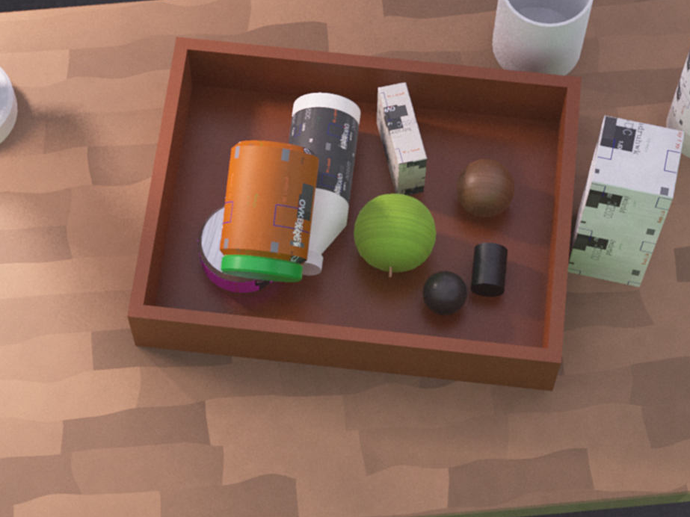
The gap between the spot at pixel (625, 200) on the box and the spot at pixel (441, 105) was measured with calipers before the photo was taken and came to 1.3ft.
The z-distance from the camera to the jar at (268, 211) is 7.6ft.
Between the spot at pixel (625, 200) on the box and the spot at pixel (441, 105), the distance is 1.3ft.
